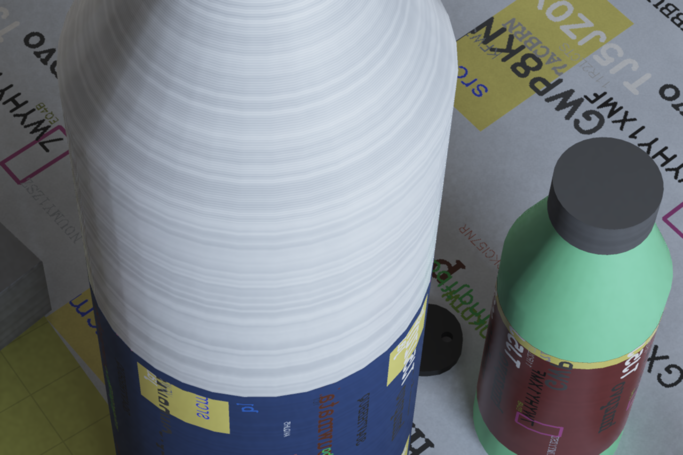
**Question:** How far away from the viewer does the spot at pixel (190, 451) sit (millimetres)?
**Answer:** 506

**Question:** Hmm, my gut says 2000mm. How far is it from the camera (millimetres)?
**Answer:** 506

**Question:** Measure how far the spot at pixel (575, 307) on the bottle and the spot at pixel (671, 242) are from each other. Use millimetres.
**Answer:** 148

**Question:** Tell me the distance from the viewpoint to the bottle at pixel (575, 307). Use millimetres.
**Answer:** 547

